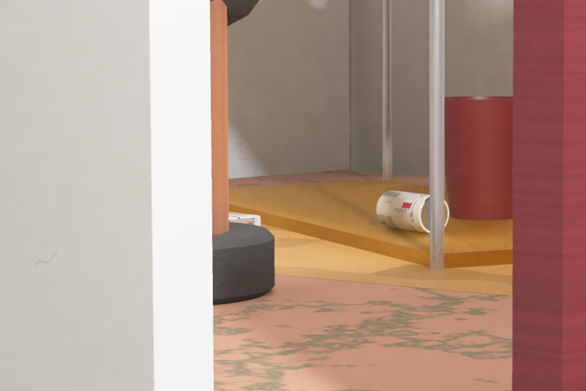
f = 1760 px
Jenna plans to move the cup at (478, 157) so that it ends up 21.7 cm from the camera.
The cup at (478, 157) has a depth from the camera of 127.9 cm.
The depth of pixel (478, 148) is 127.7 cm.
